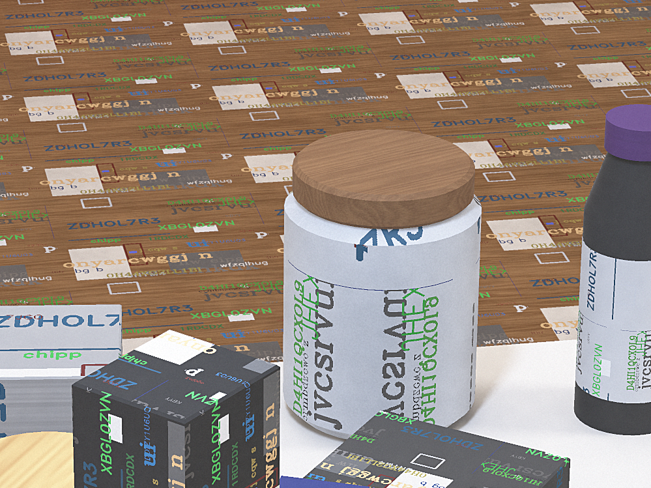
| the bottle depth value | 1.23 meters |
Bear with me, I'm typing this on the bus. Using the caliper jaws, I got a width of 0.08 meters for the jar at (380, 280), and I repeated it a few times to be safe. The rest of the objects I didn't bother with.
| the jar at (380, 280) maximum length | 0.12 meters |
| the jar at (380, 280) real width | 0.08 meters |
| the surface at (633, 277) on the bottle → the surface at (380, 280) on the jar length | 0.1 meters |
